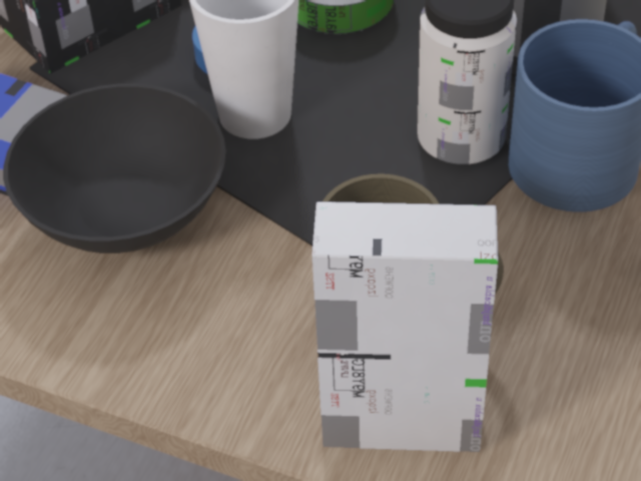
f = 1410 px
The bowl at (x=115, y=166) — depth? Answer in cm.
~96 centimeters.
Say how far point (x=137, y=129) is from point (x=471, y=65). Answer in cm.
~23.5 centimeters.
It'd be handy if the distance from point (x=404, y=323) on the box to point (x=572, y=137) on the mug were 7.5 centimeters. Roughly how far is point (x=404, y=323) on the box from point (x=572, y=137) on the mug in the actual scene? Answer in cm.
~22 centimeters.
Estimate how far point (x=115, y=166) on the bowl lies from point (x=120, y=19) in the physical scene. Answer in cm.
~14.4 centimeters.
